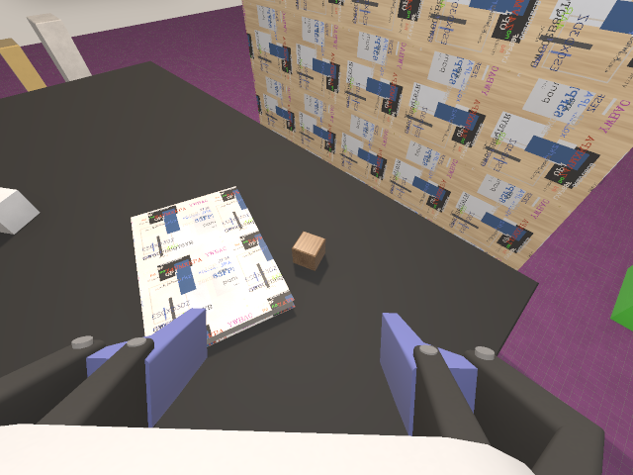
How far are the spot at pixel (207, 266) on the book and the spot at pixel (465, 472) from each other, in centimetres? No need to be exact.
Around 33 centimeters
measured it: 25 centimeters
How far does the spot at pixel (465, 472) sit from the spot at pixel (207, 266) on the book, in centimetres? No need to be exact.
25 centimeters
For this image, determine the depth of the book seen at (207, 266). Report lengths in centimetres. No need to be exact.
Around 25 centimeters
